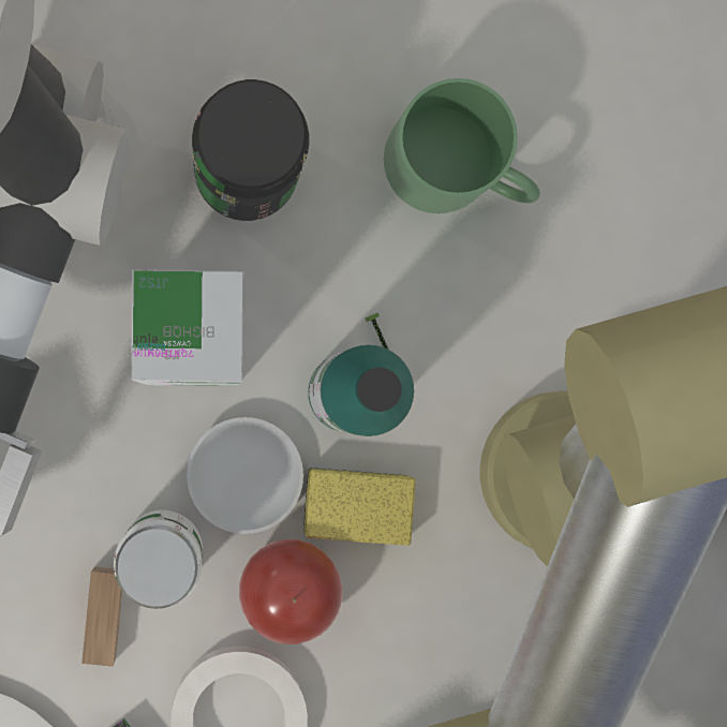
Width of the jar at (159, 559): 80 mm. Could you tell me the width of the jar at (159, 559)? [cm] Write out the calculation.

True span = 8.0 cm (from the question)
Answer: 8.0 cm
